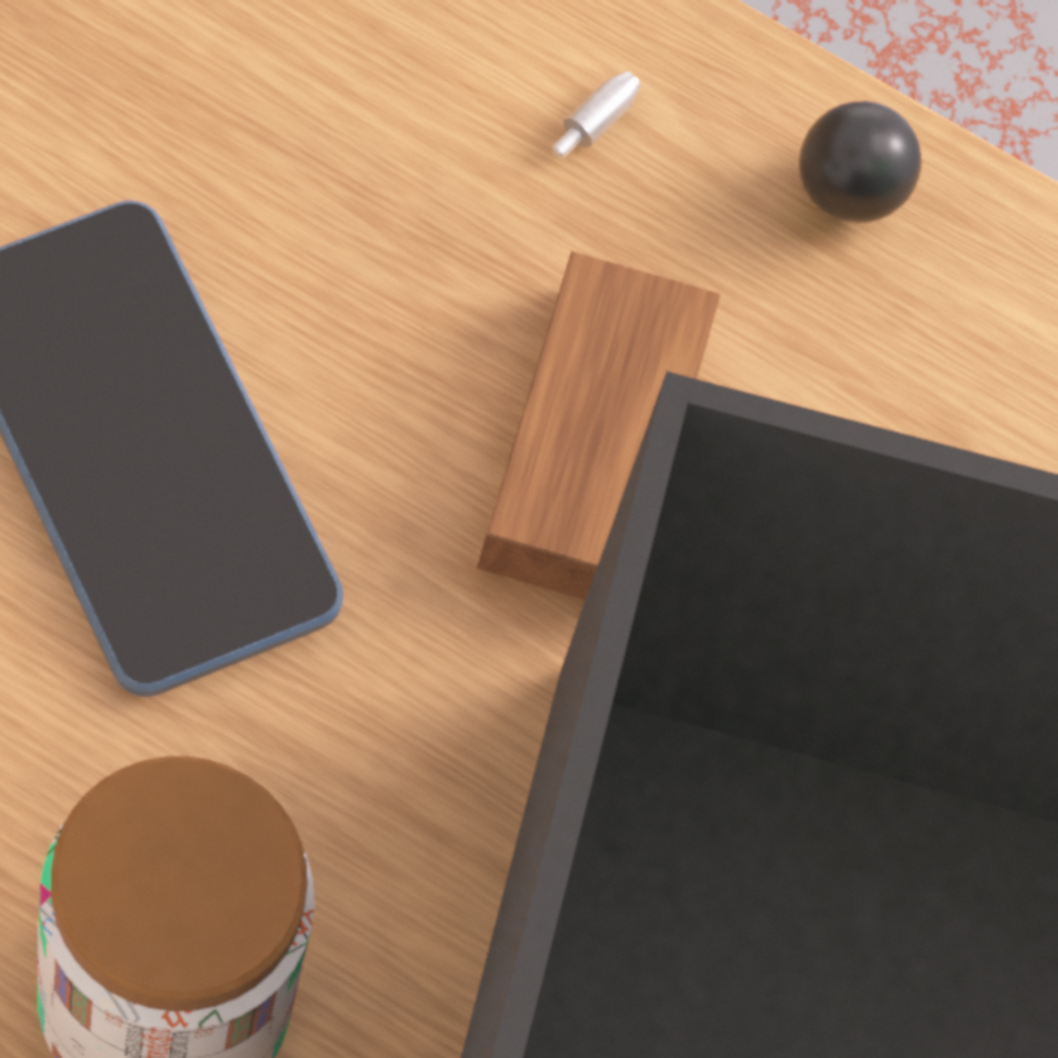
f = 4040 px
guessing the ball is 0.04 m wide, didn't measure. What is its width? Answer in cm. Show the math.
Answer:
Depth ≈ 130.9 cm
Edges: (799, 161), (920, 161)
Size in pixels = 920 − 799 = 121 px
Actual size = depth × size in pixels / focal length = 130.9 × 121 / 4040 = 3.9 cm
